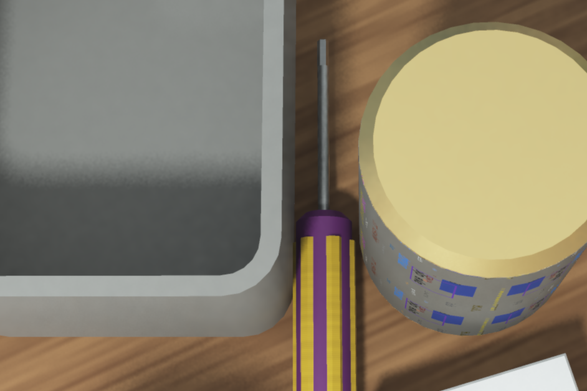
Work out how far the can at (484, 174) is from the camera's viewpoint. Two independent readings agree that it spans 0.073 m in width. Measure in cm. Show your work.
Actual span: about 7.3 cm (your figure)
Opposite edges: (369, 96), (583, 250)
Apparent span = sqrt((583 - 369)^2 + (250 - 96)^2) = 264 px
Focal length: about 1380 px
Distance from the camera = focal length * actual span / apparent span = 1380 * 7.3 / 264 = 38.2 cm
